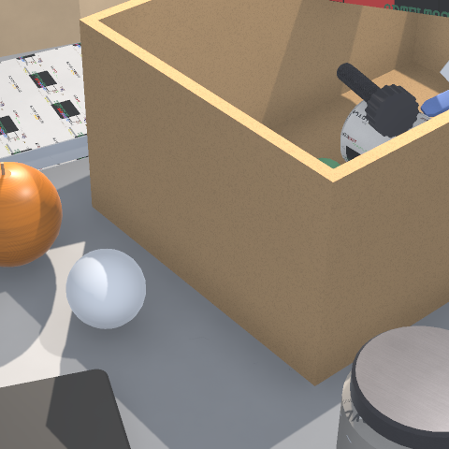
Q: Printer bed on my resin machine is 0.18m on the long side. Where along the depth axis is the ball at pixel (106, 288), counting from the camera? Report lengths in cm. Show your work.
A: True size ≈ 5.5 cm
Opposite edges: (66, 289), (145, 289)
Size in pixels = 145 - 66 = 79 px
Focal length ≈ 1170 px
Distance from the camera = focal length * true size / size in pixels = 1170 * 5.5 / 79 = 81.5 cm
